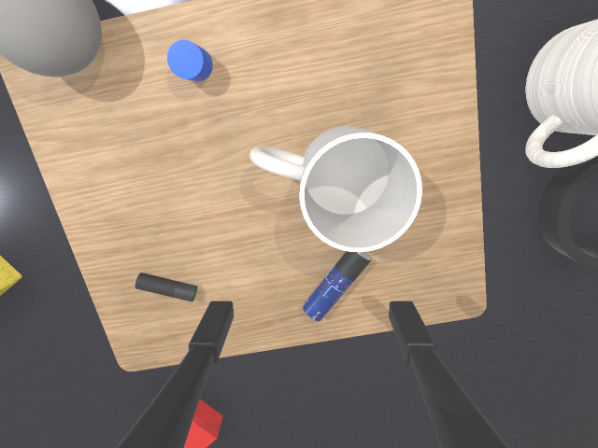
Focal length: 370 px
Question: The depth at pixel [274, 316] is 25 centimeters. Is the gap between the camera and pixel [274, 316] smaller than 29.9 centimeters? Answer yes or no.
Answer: yes

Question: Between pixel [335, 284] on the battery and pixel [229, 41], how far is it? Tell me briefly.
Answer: 15.1 centimeters

